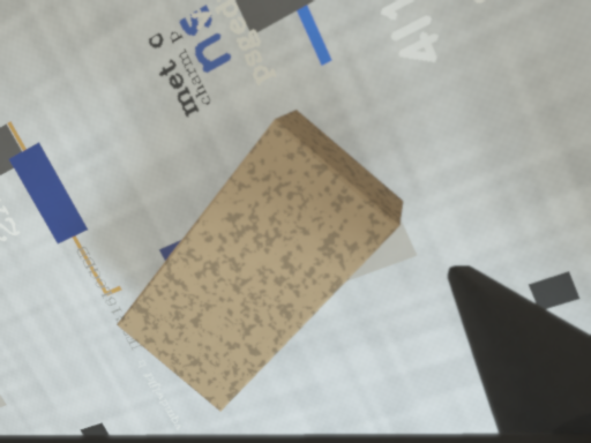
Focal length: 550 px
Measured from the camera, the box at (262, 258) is 140 mm away.
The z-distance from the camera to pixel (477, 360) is 109 mm.
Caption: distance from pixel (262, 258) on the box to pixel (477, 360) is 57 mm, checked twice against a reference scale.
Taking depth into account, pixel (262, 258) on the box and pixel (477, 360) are 57 mm apart.
